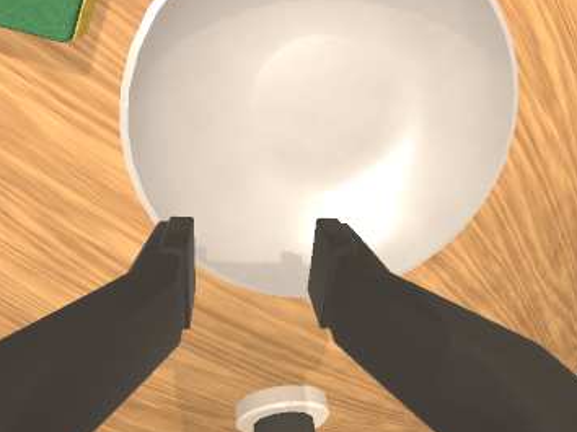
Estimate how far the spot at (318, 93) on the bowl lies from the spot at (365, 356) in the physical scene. about 0.121 m
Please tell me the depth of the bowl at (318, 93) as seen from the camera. about 0.159 m
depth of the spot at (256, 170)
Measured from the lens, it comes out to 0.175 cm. Roughly 0.175 m. The 0.175 cm figure must have the wrong number or unit.
